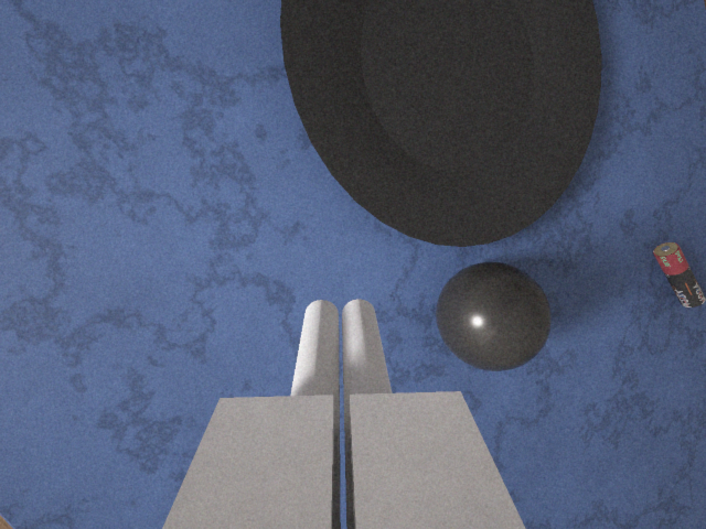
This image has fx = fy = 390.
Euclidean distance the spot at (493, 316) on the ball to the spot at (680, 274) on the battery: 24.1 centimetres
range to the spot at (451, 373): 27.4 centimetres
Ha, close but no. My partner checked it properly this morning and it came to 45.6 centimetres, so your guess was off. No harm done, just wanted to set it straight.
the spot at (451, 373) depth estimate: 45.6 centimetres
